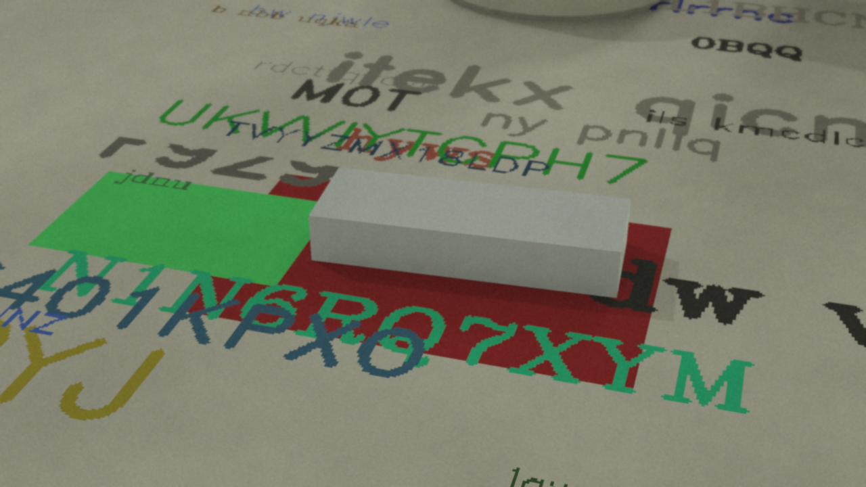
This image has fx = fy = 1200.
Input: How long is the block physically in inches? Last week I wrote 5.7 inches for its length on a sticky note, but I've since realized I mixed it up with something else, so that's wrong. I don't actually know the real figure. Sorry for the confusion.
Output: It's 3.5 inches long.
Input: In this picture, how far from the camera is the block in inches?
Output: 12.9 inches, roughly.
